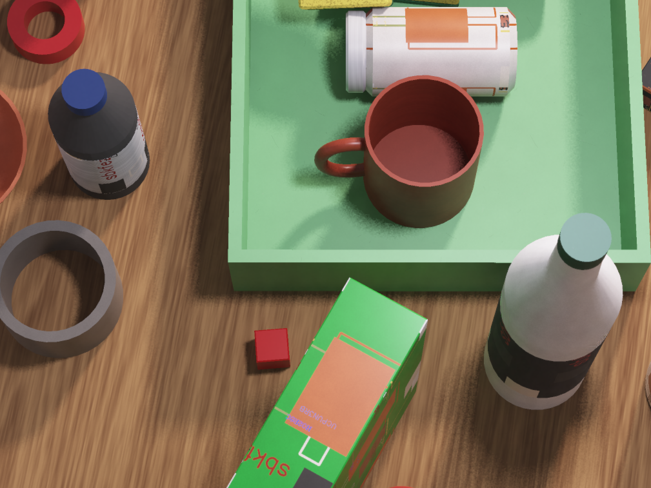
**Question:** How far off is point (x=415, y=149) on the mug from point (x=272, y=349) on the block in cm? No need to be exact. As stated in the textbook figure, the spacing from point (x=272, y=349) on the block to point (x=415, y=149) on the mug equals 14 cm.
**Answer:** 14

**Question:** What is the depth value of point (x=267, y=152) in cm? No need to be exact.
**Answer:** 102

